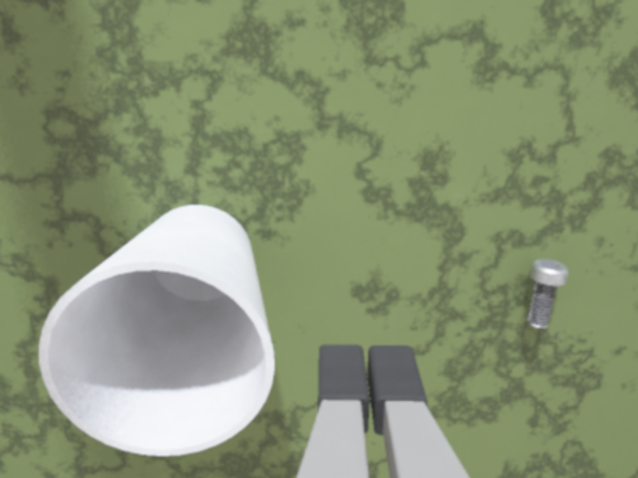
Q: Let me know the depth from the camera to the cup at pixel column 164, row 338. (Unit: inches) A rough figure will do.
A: 9 inches
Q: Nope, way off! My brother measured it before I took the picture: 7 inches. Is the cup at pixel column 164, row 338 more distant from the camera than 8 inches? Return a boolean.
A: False
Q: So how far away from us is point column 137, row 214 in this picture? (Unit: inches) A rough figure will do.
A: 7 inches
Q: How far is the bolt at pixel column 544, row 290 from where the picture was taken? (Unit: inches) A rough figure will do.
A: 8 inches
